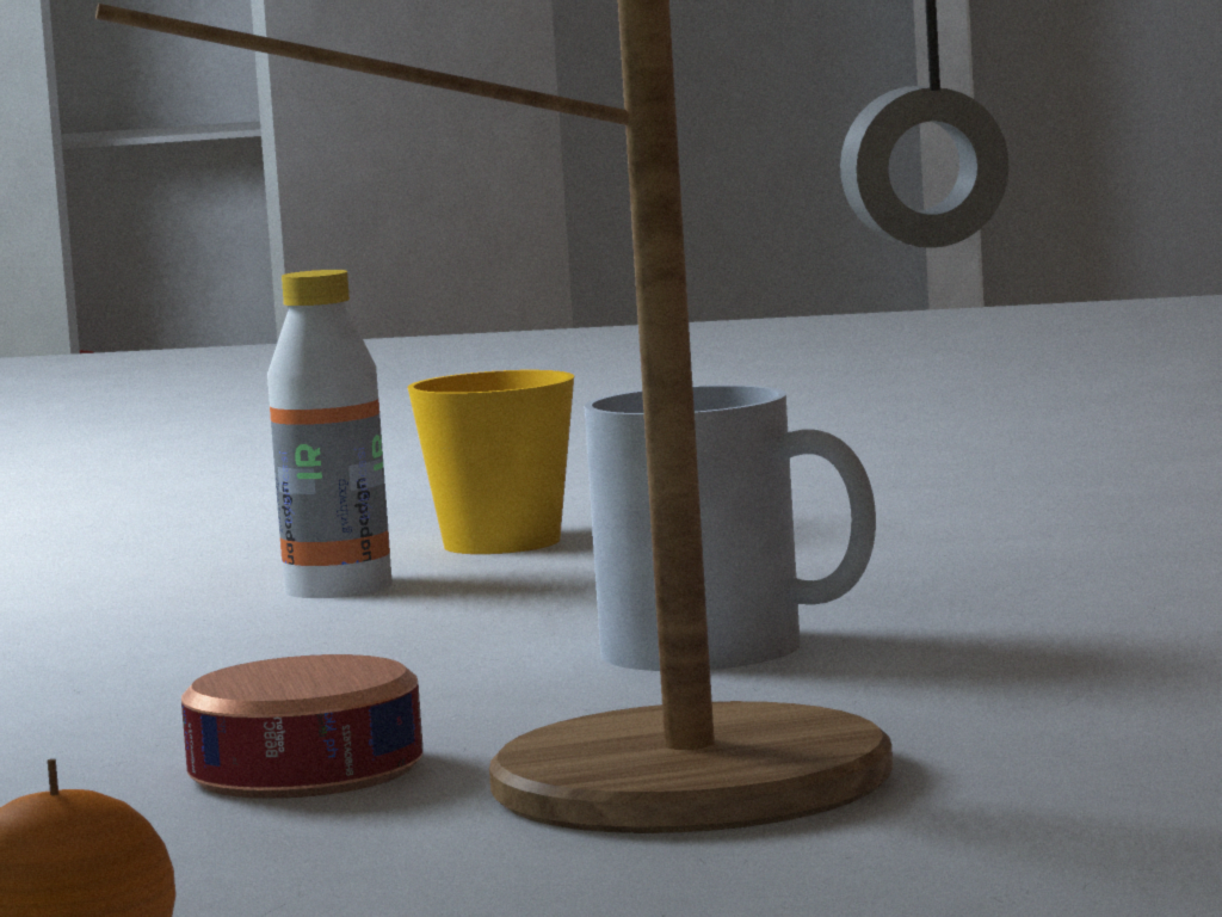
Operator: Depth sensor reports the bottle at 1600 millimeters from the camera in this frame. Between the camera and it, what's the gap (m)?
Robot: 1.6
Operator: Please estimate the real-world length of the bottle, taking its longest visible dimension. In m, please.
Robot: 0.15
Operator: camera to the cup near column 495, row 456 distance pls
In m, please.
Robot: 1.68
